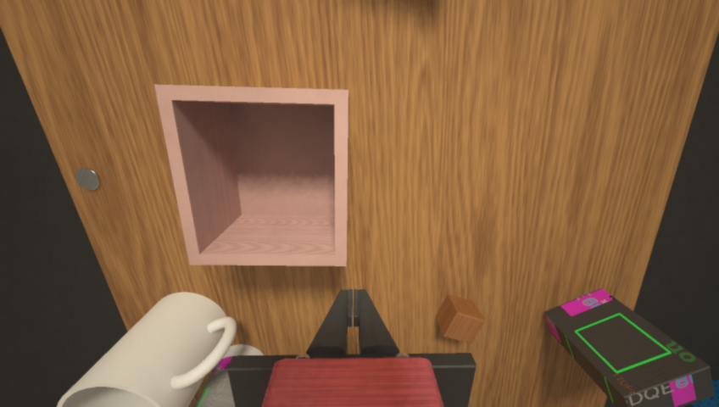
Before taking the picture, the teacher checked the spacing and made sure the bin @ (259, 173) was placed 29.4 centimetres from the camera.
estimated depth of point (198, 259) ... 22.5 centimetres
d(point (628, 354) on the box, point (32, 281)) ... 238.2 centimetres
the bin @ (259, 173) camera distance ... 29.4 centimetres
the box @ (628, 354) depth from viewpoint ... 28.2 centimetres
